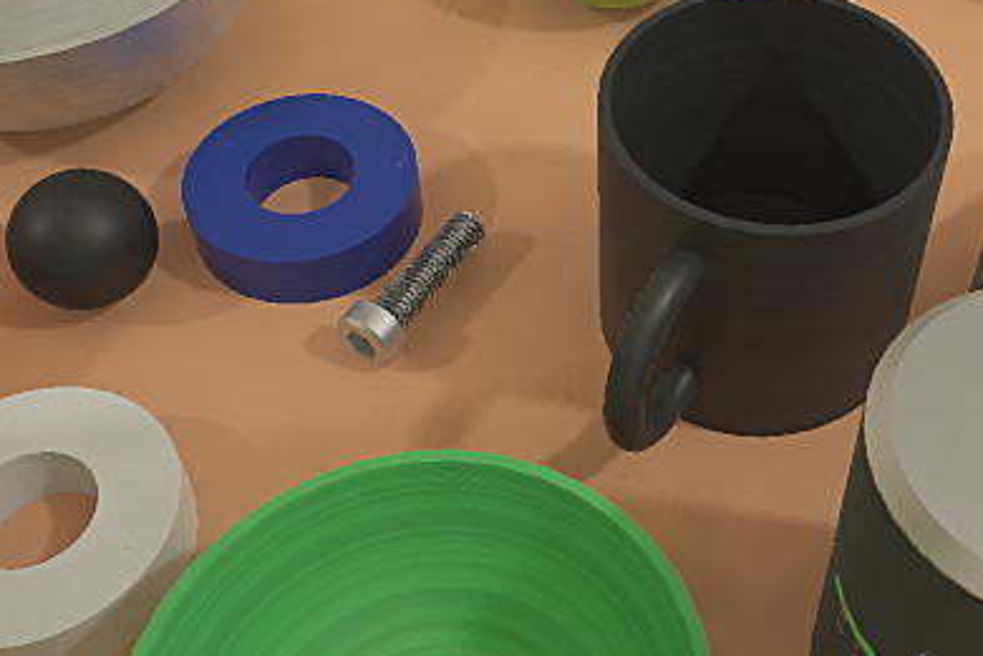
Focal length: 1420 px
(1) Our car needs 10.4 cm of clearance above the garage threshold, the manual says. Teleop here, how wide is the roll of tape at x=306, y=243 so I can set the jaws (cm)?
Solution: about 6.5 cm
